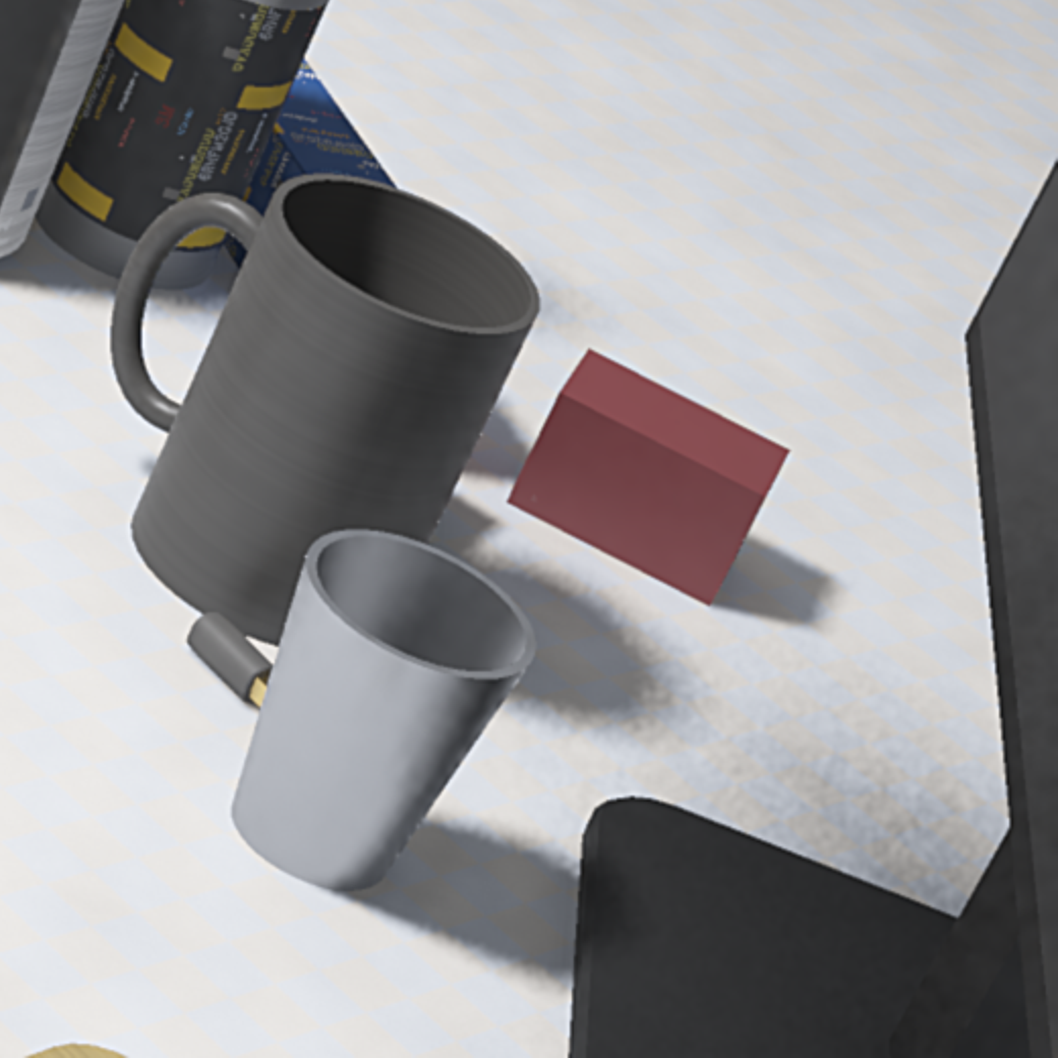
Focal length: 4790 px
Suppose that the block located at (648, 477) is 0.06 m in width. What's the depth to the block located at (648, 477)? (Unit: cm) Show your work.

True size ≈ 6.0 cm (given)
Opposite edges: (545, 423), (749, 528)
Apparent size = √((749 − 545)² + (528 − 423)²) = 229 px
Depth = focal length × true size / apparent size = 4790 × 6.0 / 229 = 125.5 cm
